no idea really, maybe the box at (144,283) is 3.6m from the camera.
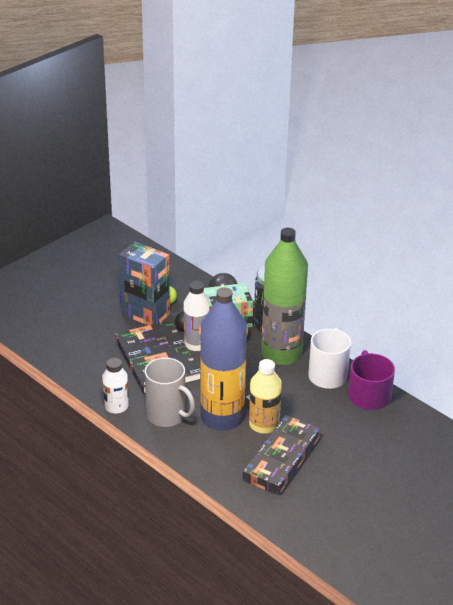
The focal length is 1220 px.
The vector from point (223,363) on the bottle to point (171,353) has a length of 0.28m.
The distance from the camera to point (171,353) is 2.59m.
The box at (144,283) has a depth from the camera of 2.63m.
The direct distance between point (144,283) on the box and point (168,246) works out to 1.66m.
